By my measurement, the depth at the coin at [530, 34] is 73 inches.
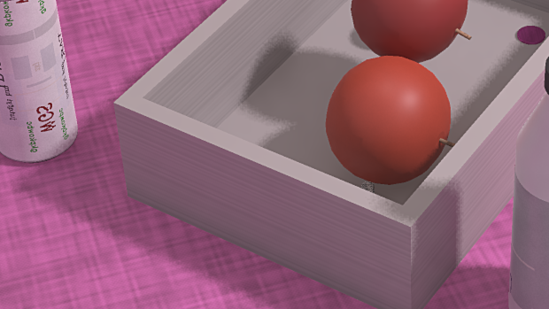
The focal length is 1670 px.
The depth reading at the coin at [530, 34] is 73 inches.
